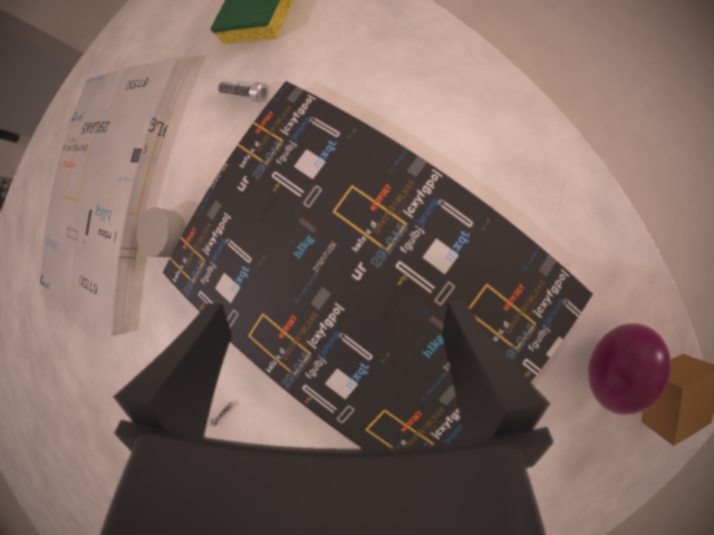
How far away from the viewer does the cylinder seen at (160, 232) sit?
Roughly 20.3 cm.

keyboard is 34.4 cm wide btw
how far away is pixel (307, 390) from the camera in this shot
Roughly 18.8 cm.

